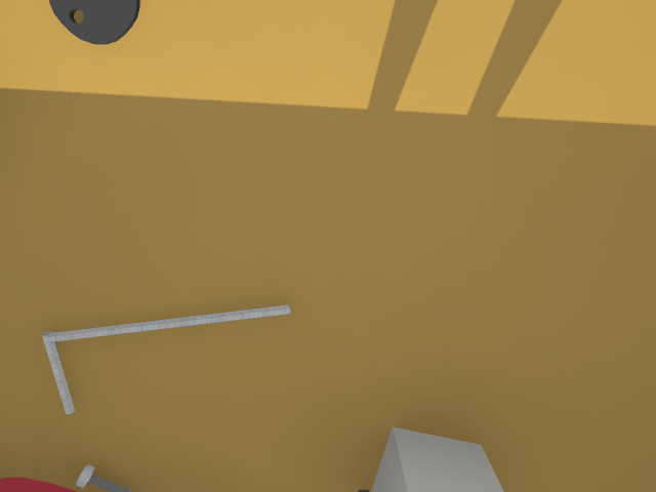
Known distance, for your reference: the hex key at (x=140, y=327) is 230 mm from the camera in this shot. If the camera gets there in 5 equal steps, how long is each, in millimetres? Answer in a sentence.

That would be 46 mm.

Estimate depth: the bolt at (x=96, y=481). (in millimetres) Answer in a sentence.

The z-distance from the camera to the bolt at (x=96, y=481) is 250 mm.

